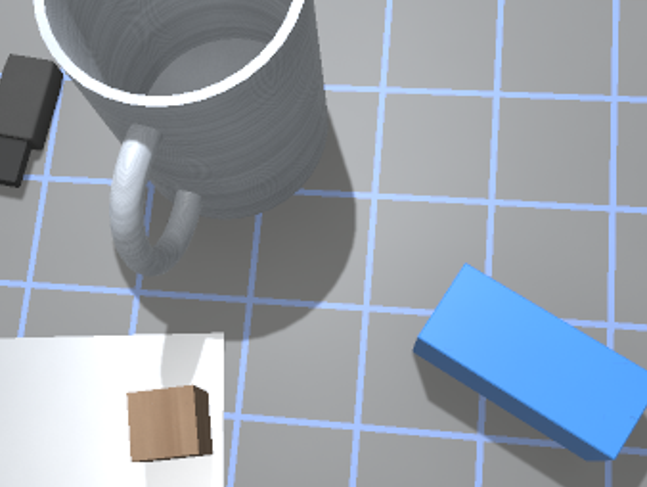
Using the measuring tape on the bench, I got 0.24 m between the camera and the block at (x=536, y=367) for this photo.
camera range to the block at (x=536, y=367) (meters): 0.24
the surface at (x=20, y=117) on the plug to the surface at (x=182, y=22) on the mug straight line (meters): 0.076
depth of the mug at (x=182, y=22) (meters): 0.298
